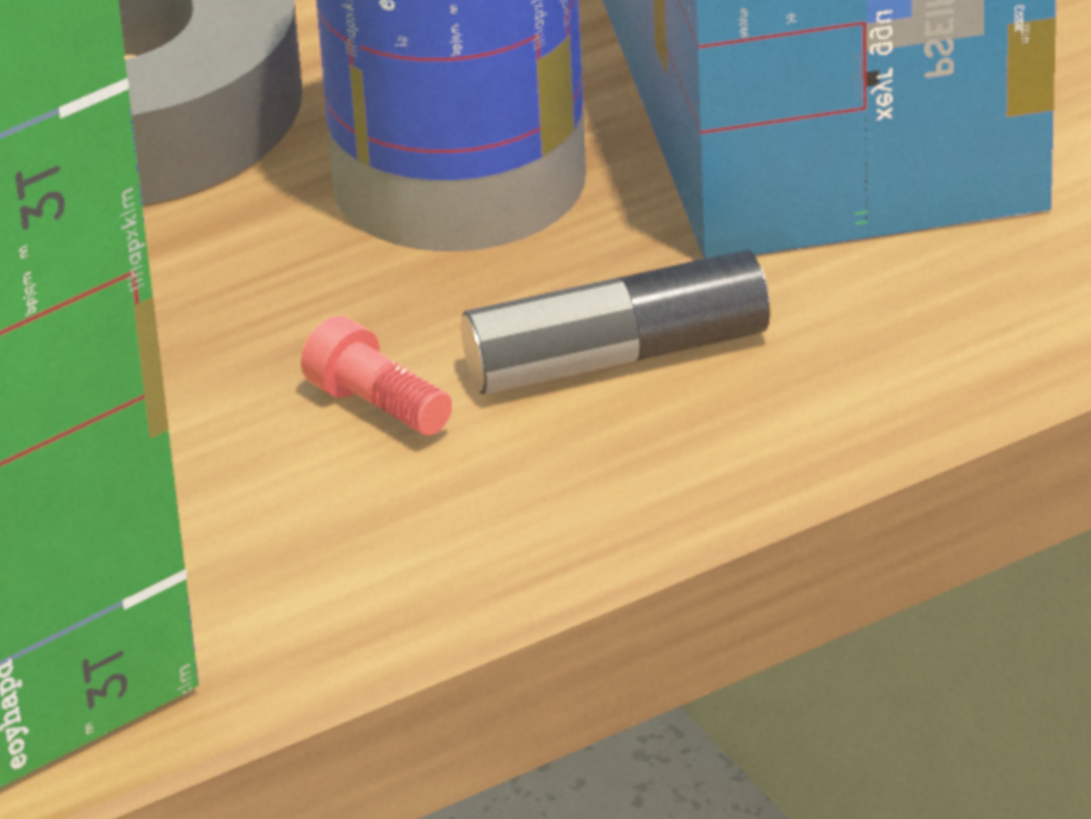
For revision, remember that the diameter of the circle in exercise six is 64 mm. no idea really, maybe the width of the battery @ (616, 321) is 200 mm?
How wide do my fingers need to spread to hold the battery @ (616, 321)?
14 mm
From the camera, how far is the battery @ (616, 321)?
755 mm
